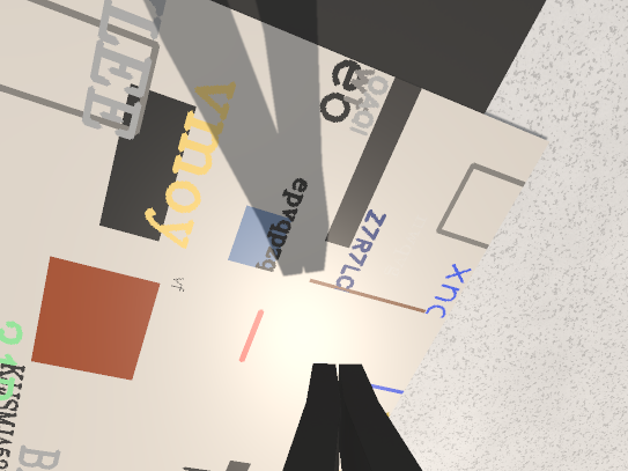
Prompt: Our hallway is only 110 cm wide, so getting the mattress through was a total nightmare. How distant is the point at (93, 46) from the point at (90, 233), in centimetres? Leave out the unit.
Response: 5.7

